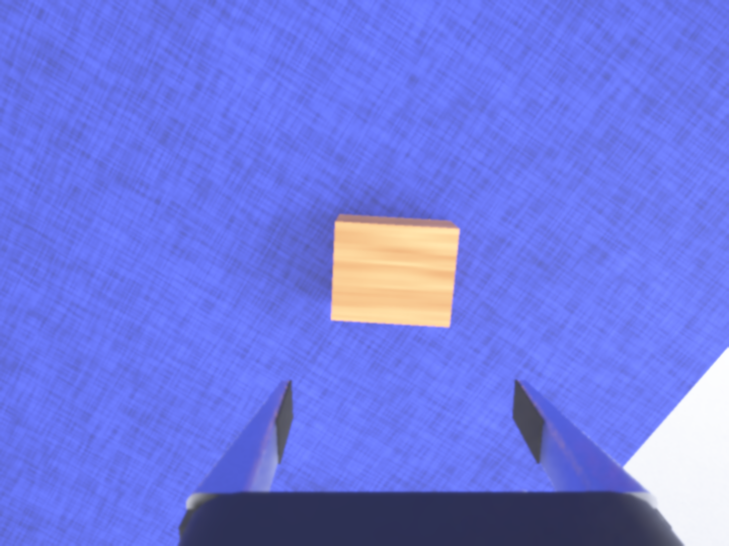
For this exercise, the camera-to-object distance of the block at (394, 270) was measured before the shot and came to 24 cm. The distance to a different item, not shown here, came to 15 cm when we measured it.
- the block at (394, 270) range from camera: 24 cm
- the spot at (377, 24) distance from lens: 24 cm
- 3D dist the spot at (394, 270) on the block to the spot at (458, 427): 11 cm
